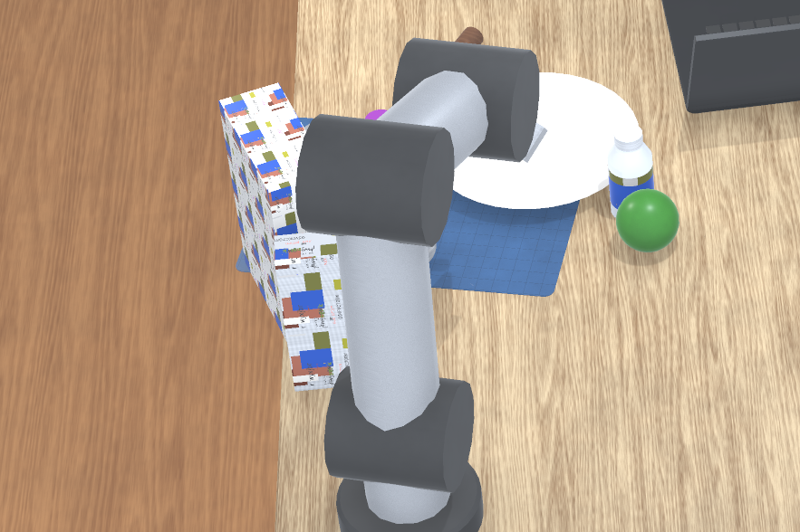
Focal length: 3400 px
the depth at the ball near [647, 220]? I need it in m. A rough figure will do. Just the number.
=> 3.5
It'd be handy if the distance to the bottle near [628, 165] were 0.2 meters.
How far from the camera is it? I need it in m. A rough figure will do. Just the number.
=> 3.6
